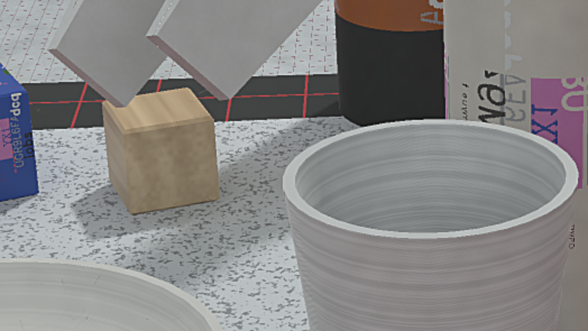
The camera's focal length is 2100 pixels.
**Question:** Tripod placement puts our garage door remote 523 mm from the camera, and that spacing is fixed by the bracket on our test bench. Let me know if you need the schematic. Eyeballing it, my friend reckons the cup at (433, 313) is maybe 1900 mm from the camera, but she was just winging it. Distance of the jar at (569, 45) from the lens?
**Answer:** 570 mm.

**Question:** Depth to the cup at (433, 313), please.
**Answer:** 488 mm.

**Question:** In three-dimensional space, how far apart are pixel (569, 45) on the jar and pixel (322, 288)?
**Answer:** 116 mm.

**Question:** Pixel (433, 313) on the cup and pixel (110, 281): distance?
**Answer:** 154 mm.

